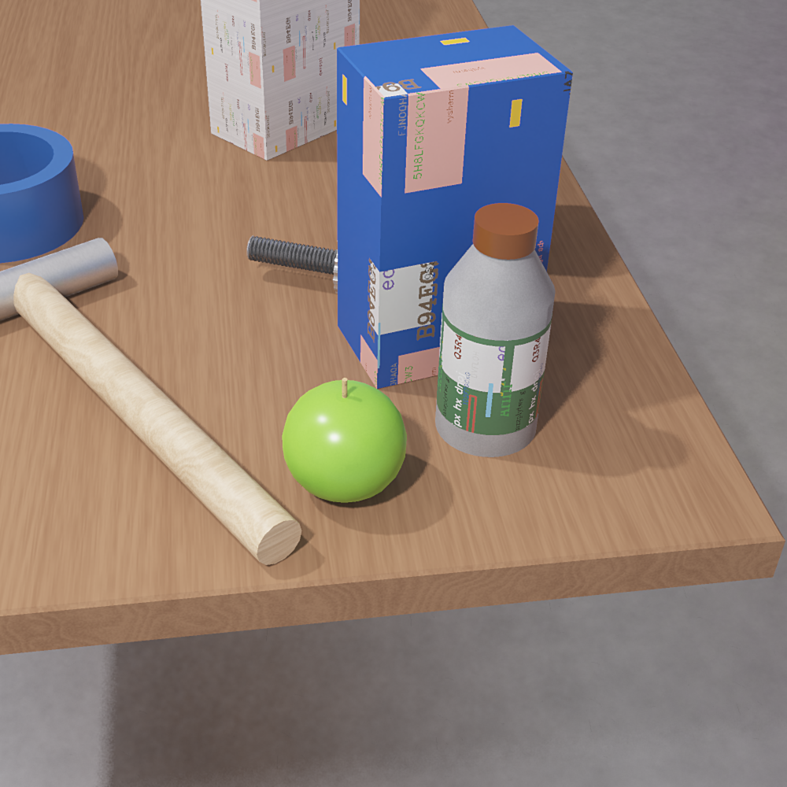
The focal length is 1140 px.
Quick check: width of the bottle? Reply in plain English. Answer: It's about 5.3 cm across.
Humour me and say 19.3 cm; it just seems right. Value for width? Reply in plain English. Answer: 5.3 cm
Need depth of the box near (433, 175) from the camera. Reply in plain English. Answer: 56 cm, roughly.
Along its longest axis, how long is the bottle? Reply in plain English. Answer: I'd say 13.1 cm.
